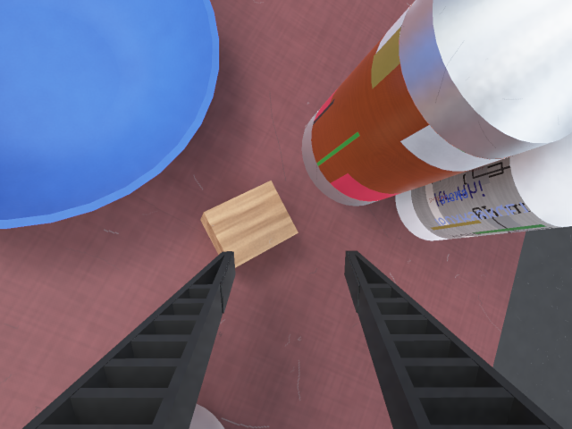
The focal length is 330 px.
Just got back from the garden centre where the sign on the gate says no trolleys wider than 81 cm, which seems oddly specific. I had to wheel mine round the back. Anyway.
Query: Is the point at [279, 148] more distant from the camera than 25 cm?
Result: no
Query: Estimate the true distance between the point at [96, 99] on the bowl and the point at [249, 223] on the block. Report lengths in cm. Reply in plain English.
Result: Roughly 10 cm.
